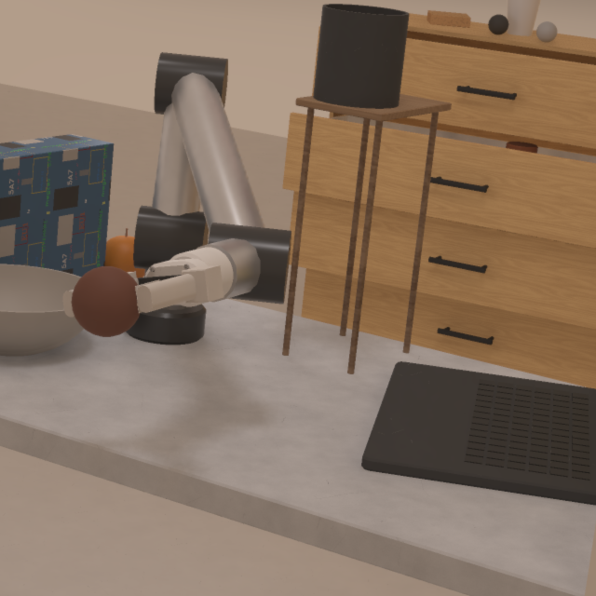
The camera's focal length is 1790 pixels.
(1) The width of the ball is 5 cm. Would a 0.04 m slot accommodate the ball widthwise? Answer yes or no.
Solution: no
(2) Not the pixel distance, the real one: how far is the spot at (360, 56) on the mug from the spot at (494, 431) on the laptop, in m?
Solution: It comes to 0.4 m.
